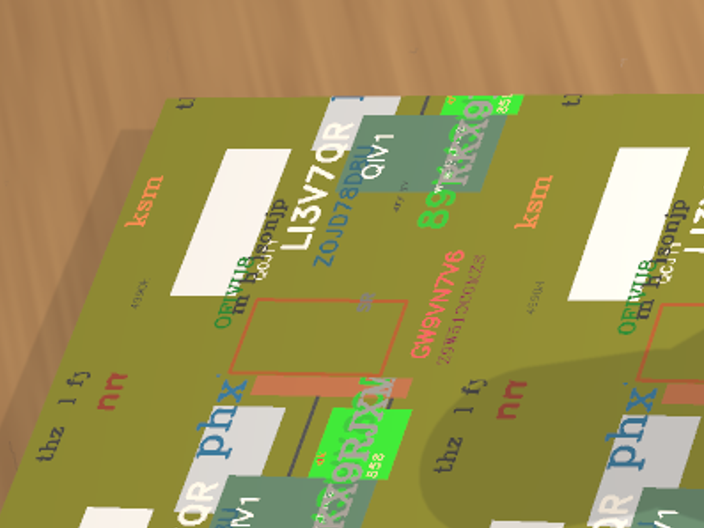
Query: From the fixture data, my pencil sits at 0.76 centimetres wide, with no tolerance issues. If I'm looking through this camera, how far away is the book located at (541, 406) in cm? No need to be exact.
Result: The camera sees the book located at (541, 406) at a depth of 109 centimetres.
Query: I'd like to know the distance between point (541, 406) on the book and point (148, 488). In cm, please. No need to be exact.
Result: Point (541, 406) on the book and point (148, 488) are 9 centimetres apart.
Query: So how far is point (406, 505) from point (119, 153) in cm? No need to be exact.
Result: Point (406, 505) and point (119, 153) are 15 centimetres apart.
